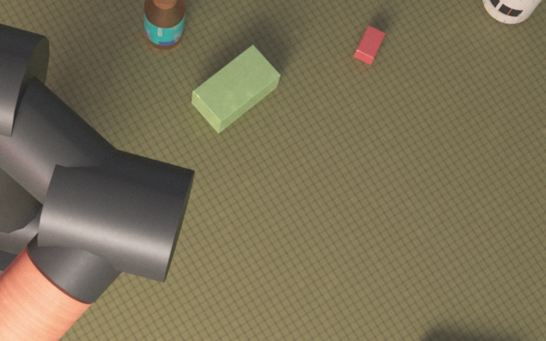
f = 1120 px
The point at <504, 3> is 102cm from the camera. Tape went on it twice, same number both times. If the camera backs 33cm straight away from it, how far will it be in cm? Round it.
135cm
